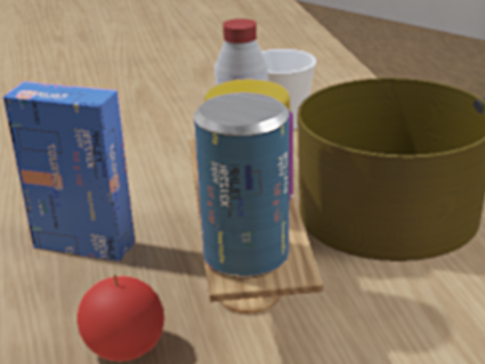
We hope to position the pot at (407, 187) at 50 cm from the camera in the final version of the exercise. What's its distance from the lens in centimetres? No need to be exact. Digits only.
77
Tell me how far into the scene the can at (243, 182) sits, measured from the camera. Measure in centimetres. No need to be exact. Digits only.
57
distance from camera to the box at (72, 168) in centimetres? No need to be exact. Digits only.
78
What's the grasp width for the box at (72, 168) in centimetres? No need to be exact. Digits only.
10
